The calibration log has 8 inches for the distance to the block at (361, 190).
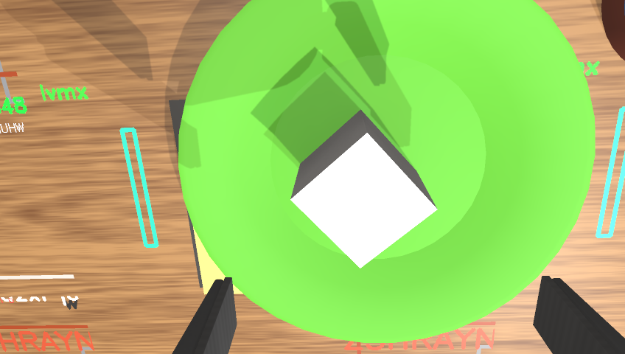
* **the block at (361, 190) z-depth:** 8 inches
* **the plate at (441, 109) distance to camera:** 9.6 inches
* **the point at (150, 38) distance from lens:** 9.7 inches
